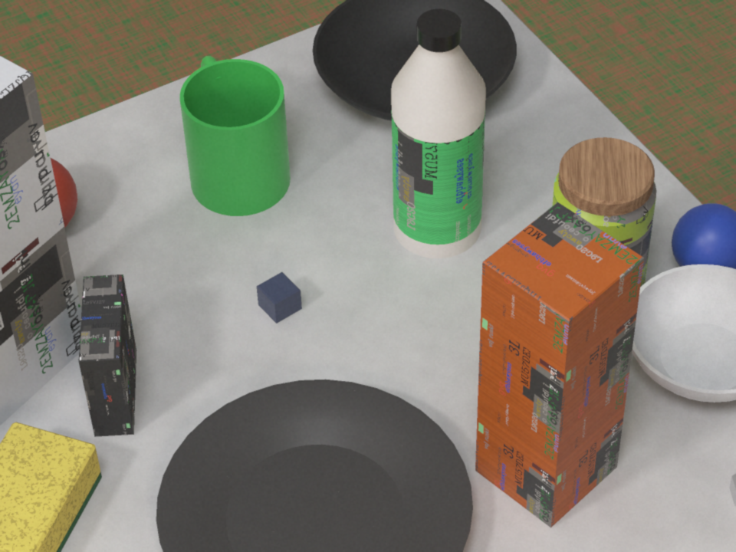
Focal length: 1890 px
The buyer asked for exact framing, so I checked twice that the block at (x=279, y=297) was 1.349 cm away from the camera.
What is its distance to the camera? About 1.349 meters, going by the photo. Is 1.349 cm a typo?
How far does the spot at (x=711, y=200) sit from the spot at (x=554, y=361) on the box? roughly 1.596 meters
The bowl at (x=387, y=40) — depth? roughly 1.557 meters
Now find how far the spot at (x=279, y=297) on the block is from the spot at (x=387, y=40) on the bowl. roughly 0.306 meters
